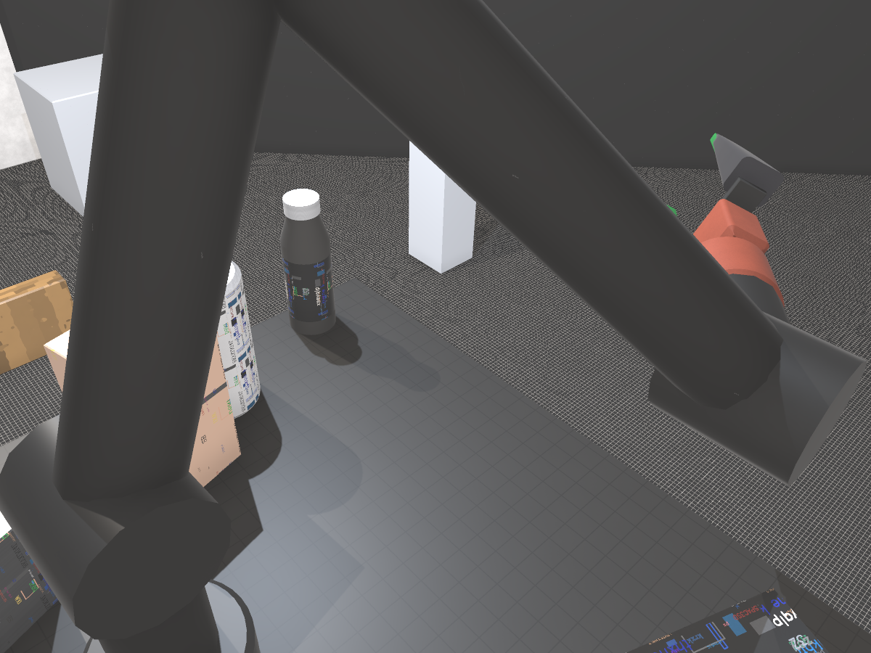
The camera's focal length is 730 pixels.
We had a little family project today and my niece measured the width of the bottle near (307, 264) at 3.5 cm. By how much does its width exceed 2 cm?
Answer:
That comes to 1.5 cm.
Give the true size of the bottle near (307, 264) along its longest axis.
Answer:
11.1 cm.
